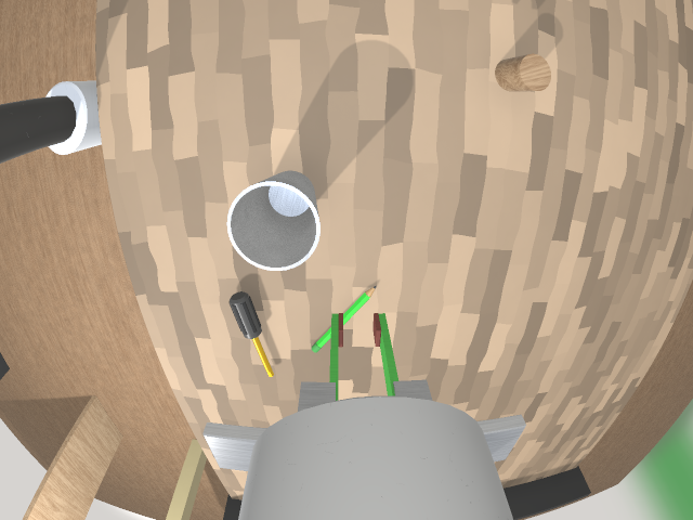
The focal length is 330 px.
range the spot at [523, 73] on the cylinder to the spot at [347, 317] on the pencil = 32.4 centimetres
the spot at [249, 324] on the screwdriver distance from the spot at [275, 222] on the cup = 13.4 centimetres
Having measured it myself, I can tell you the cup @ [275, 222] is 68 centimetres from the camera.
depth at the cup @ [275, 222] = 68 centimetres
